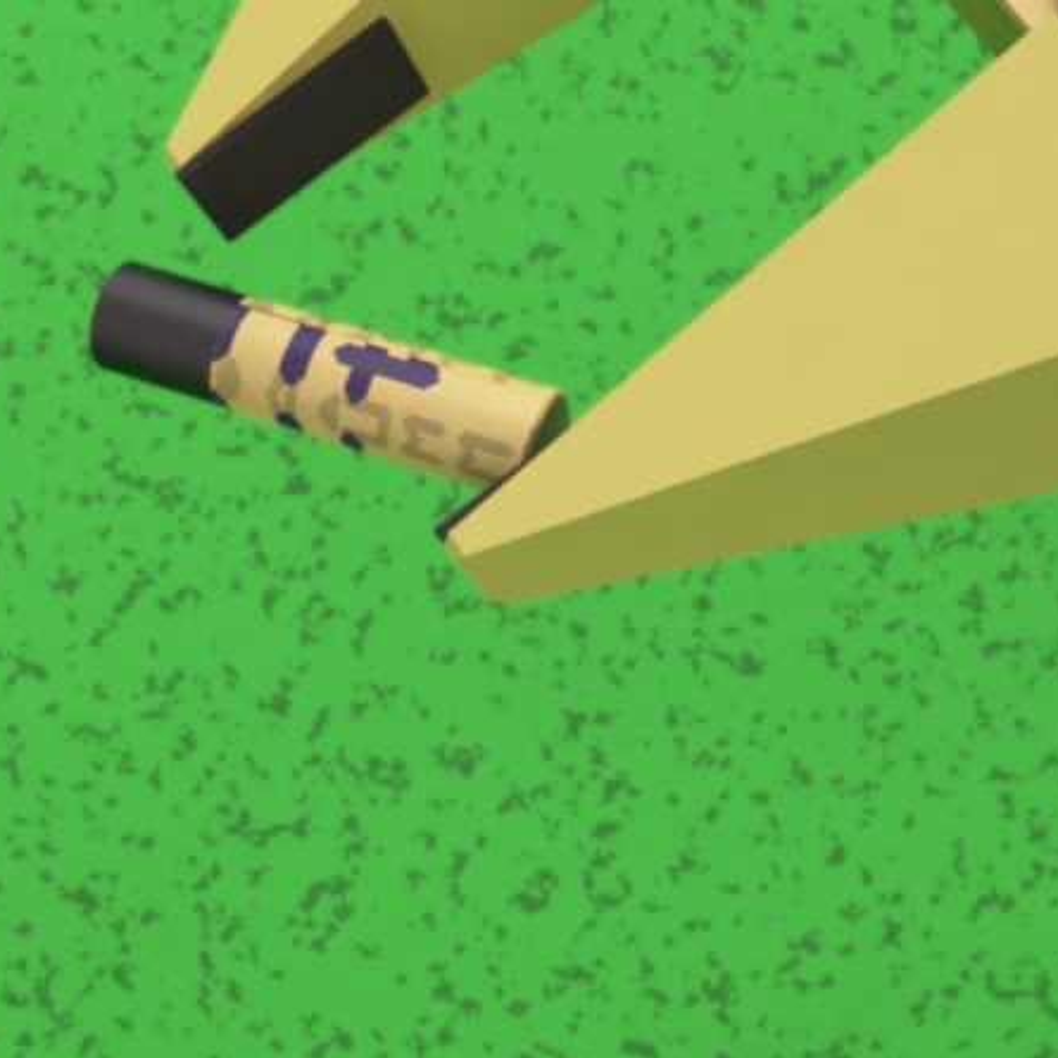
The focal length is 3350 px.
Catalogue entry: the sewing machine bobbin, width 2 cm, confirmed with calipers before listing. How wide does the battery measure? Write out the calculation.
Depth ≈ 29.9 cm
Edges: (311, 433), (344, 324)
Span in pixels = √((344 − 311)² + (433 − 324)²) = 114 px
True span = depth × span in pixels / focal length = 29.9 × 114 / 3350 = 1.0 cm
